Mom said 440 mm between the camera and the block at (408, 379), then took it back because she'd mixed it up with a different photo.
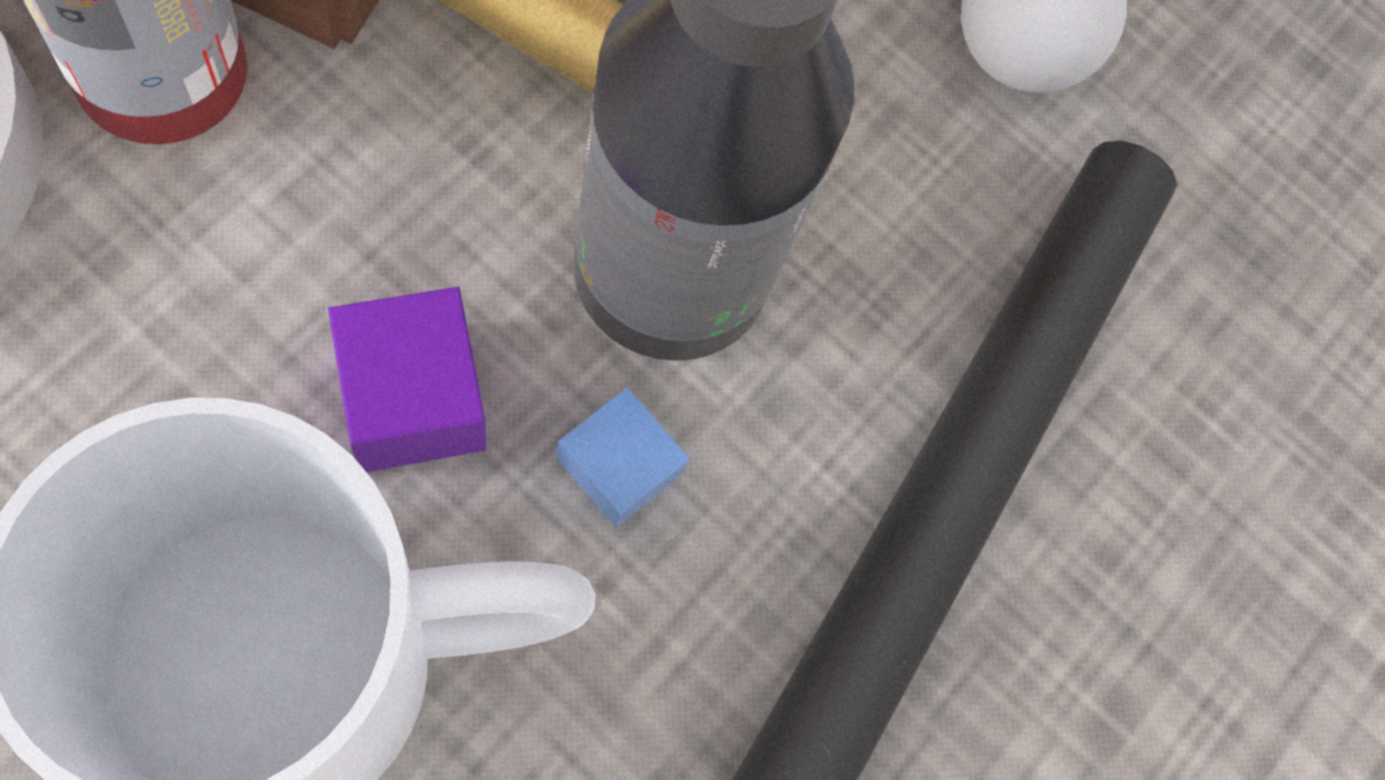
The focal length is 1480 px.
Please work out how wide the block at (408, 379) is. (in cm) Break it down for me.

Distance from the camera ~ 34.2 cm
Edge pixels: (341, 390), (475, 368)
Apparent size = sqrt((475 - 341)**2 + (390 - 368)**2) = 136 px
Real size = distance from the camera * apparent size / focal length = 34.2 * 136 / 1480 = 3.1 cm
